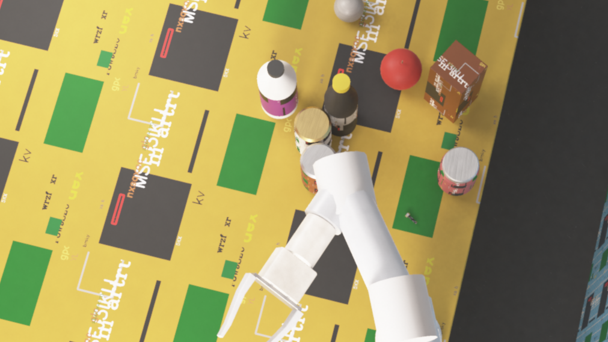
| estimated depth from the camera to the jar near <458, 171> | 2.42 meters |
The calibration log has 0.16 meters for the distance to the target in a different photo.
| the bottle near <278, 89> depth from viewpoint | 2.41 meters |
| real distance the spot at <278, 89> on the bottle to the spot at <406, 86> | 0.26 meters |
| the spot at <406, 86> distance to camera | 2.52 meters |
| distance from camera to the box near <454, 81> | 2.38 meters |
